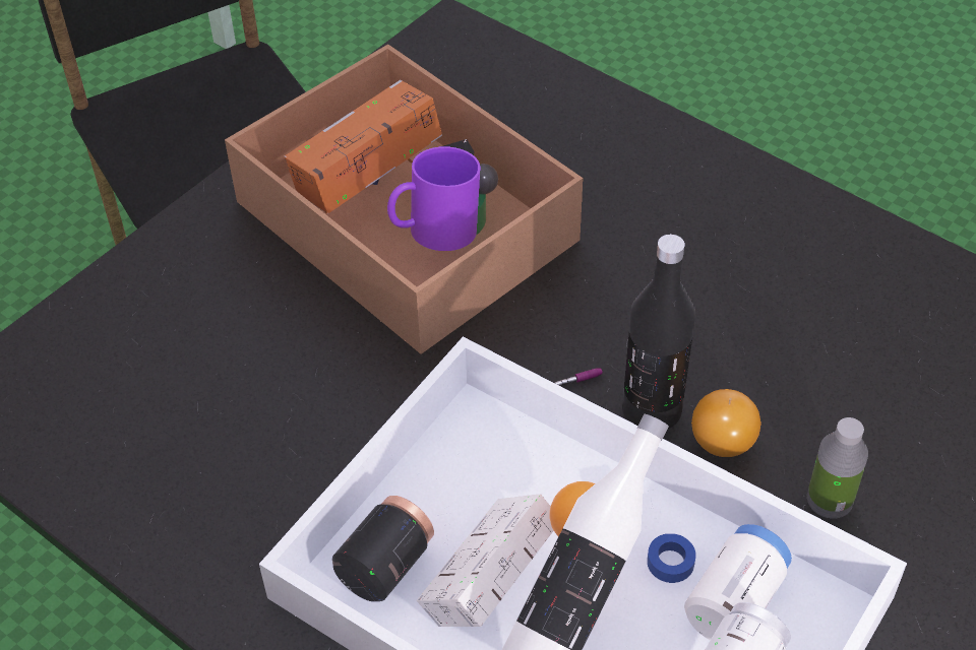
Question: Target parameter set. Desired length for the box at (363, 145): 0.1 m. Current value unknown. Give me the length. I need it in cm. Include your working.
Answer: Distance ~ 202.4 cm
Opposite edges: (297, 190), (433, 100)
Size in pixels = sqrt((433 - 297)**2 + (190 - 100)**2) = 163 px
Focal length ~ 1470 px
Physical size = distance * size in pixels / focal length = 202.4 * 163 / 1470 = 22.4 cm
